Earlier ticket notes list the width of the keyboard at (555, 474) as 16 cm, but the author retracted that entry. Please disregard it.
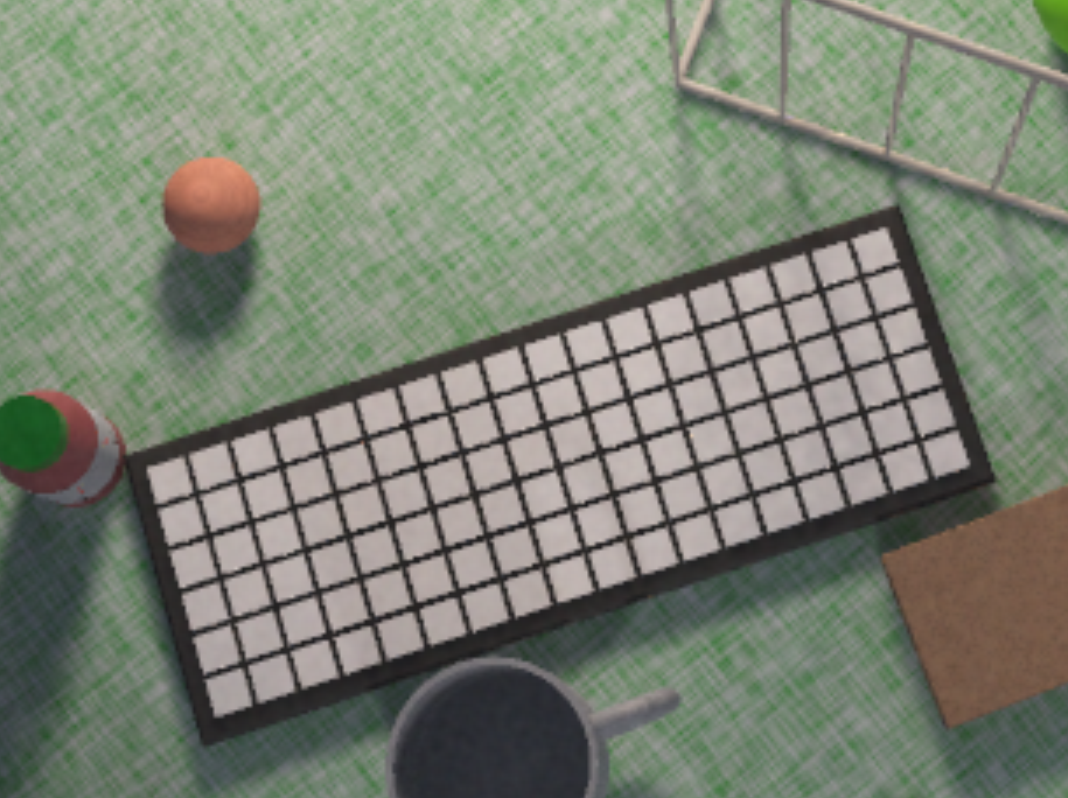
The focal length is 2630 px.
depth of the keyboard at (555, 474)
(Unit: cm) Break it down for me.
Actual size ≈ 12.8 cm
Edges: (506, 335), (599, 614)
Apparent size = √((599 − 506)² + (614 − 335)²) = 294 px
Depth = focal length × actual size / apparent size = 2630 × 12.8 / 294 = 114.5 cm
